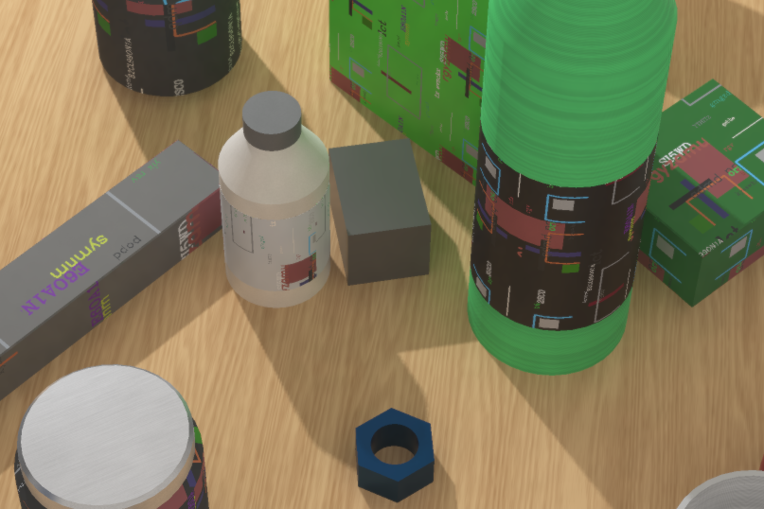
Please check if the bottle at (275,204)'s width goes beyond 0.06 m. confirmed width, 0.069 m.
yes
